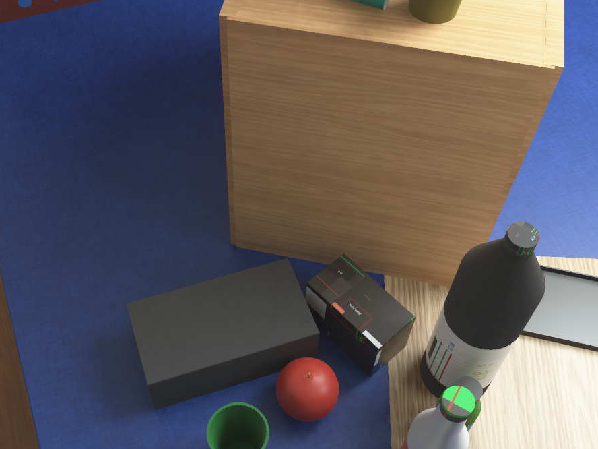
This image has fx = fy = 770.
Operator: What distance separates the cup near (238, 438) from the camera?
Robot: Roughly 92.4 cm
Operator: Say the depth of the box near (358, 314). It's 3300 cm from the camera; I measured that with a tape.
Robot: It looks closer to 94.6 cm, so I'd double-check that 3300 cm.
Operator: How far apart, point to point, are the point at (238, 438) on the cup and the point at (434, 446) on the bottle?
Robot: Roughly 25.7 cm
